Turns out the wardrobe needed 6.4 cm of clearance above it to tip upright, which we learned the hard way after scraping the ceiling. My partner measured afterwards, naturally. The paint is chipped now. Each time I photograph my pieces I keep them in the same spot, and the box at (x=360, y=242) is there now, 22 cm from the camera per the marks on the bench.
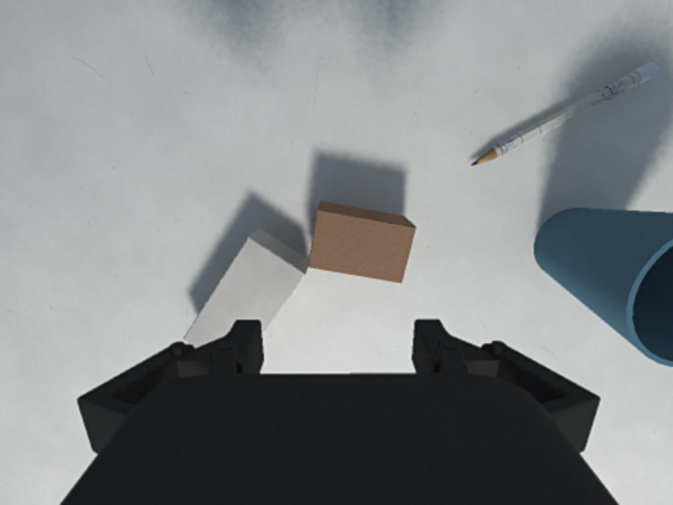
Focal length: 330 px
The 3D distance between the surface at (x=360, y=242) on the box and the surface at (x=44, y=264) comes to 25.3 cm.
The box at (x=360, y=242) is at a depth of 22 cm.
